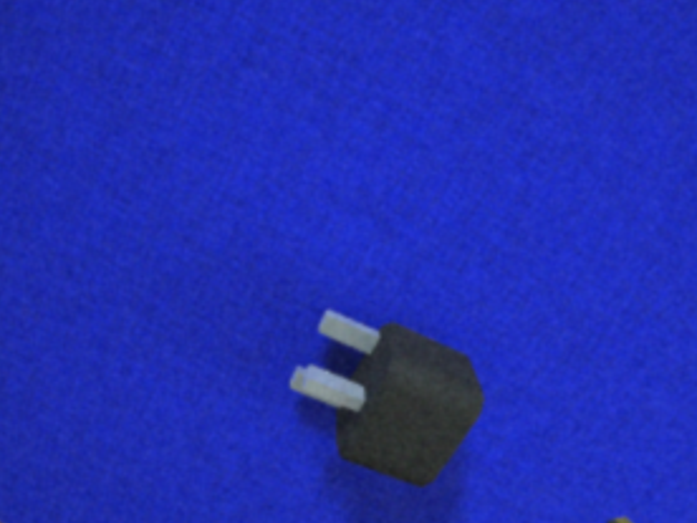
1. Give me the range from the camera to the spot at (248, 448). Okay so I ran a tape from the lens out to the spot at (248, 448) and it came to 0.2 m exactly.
0.2 m
